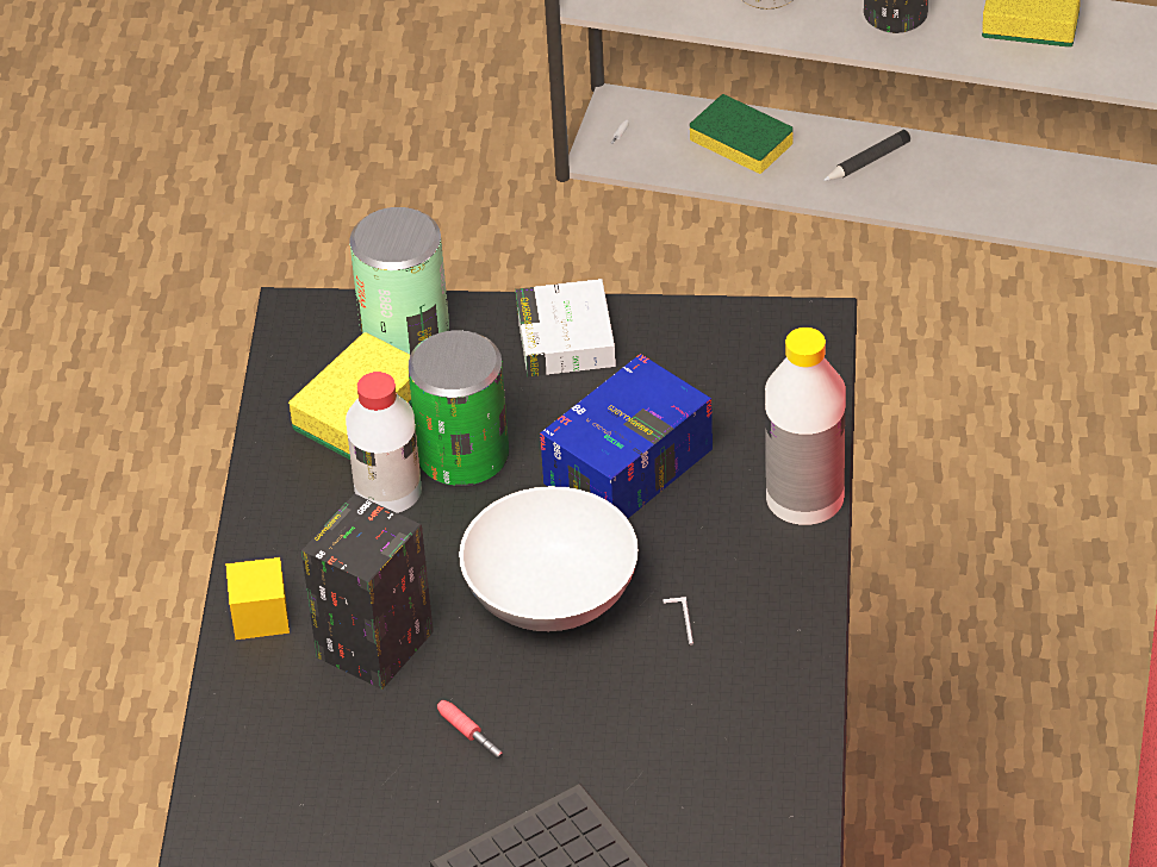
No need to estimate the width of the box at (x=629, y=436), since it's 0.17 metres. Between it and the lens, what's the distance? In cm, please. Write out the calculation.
Physical size ≈ 17.0 cm, as given
Edge pixels: (569, 487), (693, 387)
Size in the image = √((693 − 569)² + (487 − 387)²) = 159 px
Focal length ≈ 3780 px
Distance = focal length × physical size / size in the image = 3780 × 17.0 / 159 = 404.2 cm
